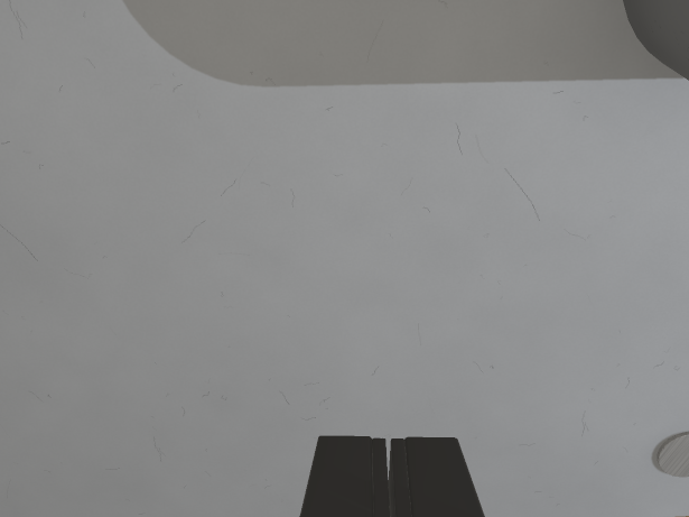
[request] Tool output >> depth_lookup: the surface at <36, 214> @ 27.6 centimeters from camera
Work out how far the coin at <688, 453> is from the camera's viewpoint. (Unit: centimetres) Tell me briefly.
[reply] The camera is 32.9 centimeters from the coin at <688, 453>.
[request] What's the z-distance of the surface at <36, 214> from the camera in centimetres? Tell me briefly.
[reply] The depth is 27.6 centimeters.
